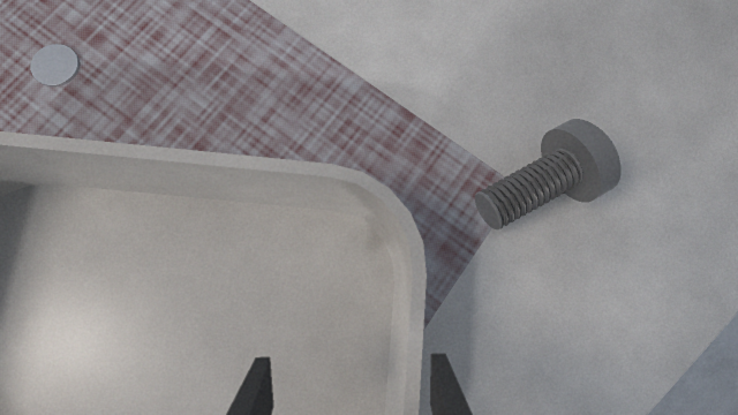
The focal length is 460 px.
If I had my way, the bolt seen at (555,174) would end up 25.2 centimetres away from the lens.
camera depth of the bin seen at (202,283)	20.8 centimetres.
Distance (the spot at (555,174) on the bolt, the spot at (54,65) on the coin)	24.8 centimetres.
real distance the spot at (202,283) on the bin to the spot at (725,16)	31.7 centimetres.
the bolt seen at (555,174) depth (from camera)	20.2 centimetres.
